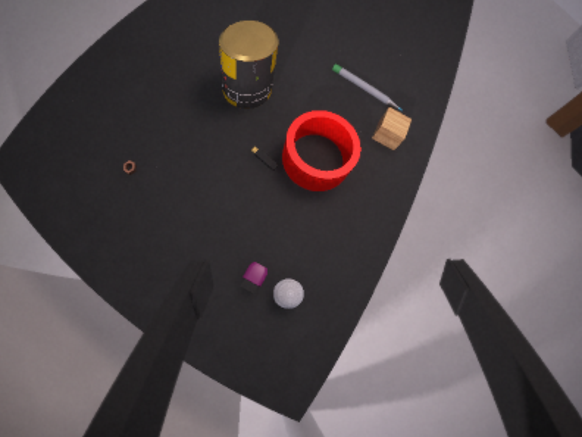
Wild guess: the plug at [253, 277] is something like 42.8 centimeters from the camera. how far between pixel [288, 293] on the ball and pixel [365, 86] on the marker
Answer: 33.5 centimeters
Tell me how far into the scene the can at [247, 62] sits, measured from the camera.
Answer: 32.1 centimeters
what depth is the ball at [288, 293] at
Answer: 33.6 centimeters
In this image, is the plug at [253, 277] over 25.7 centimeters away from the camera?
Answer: yes
